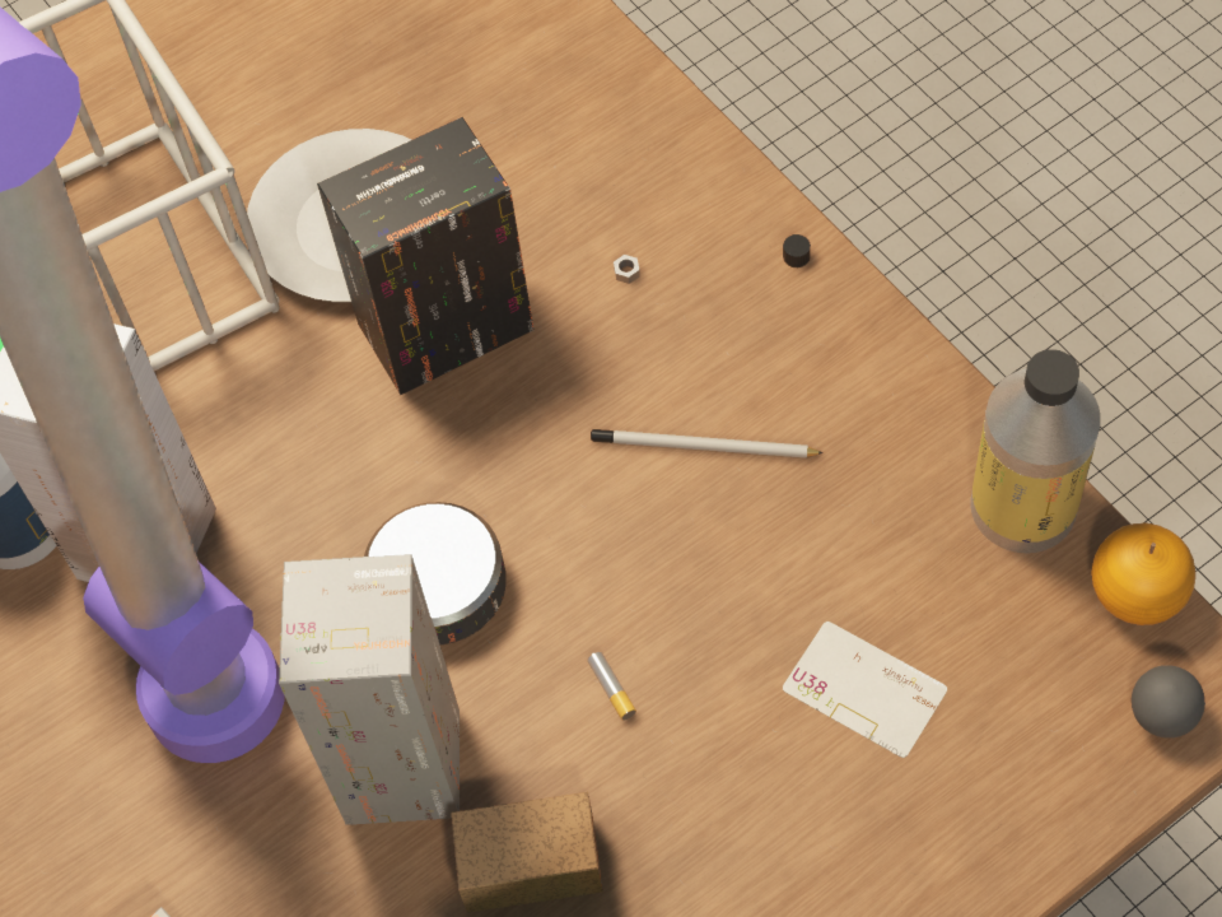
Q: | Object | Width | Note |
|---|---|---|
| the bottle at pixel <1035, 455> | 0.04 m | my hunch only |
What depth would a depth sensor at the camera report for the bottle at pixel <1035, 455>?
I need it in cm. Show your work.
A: Real span: about 6.5 cm
Endpoints: (981, 437), (1090, 464)
Apparent span = sqrt((1090 - 981)^2 + (464 - 437)^2) = 112 px
Focal length: about 2200 px
Distance = focal length * real span / apparent span = 2200 * 6.5 / 112 = 127.7 cm
